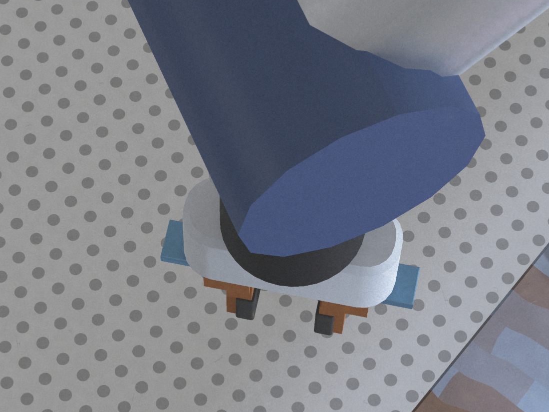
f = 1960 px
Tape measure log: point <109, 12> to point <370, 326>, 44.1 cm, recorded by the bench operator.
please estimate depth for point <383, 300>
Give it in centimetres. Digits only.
79
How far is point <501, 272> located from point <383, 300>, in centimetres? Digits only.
116.9
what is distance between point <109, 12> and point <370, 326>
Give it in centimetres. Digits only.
44.1
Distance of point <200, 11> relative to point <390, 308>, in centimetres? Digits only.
132
